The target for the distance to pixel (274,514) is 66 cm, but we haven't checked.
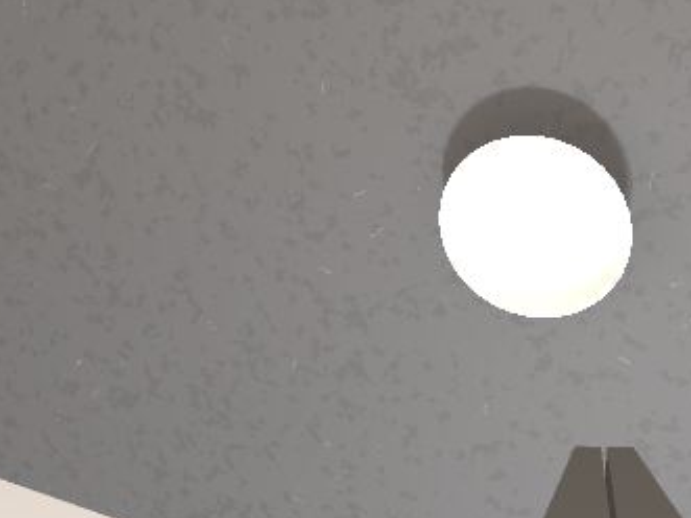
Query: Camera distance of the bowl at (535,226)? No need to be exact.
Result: That's 42 cm.
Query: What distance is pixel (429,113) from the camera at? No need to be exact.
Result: About 43 cm from the camera.
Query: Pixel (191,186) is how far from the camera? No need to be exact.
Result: Pixel (191,186) sits about 52 cm away.
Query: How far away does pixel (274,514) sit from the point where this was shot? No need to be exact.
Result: I'd estimate 61 cm.
